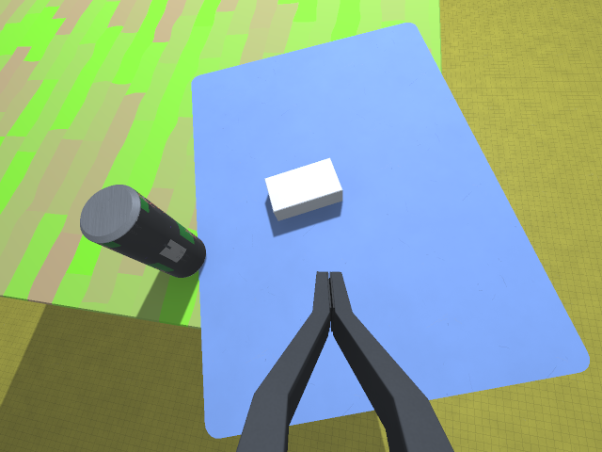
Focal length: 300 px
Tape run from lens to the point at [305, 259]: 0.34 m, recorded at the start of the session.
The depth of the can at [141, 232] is 0.25 m.
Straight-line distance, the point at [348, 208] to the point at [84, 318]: 1.44 m.
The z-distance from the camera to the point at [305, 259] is 0.34 m.
